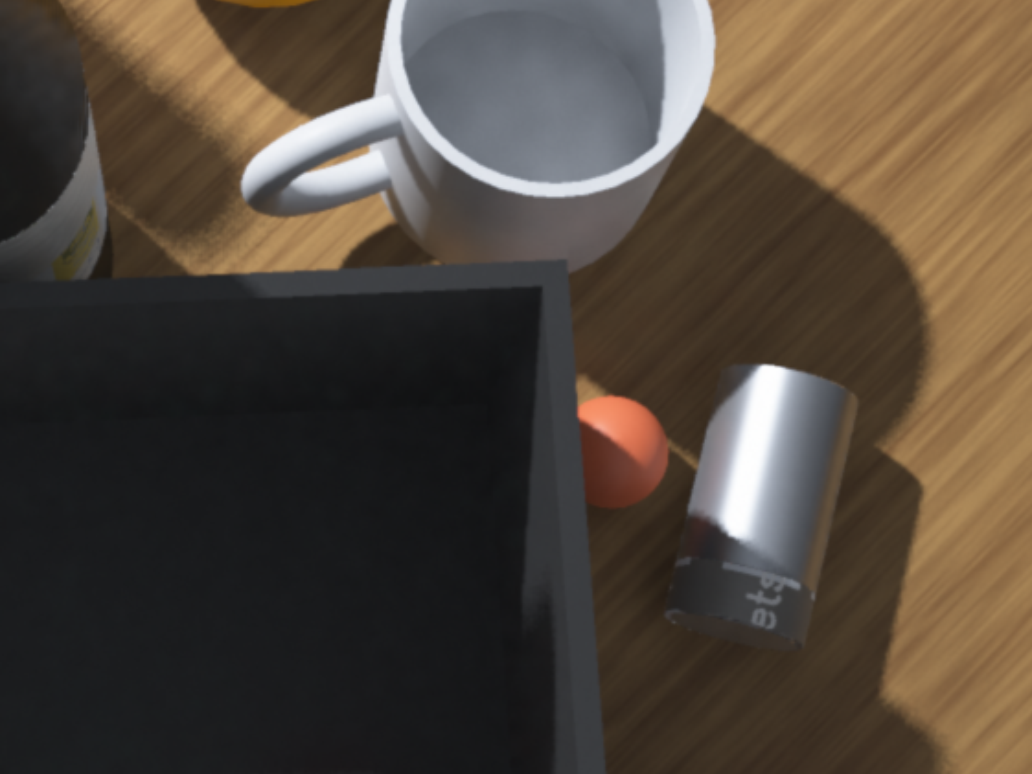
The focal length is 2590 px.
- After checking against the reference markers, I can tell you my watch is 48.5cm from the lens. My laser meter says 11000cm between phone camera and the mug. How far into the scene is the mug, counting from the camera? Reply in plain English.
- I think there's been a mix-up: it looks like 65.1cm, not 11000cm.
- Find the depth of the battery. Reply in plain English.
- That's 59.7cm.
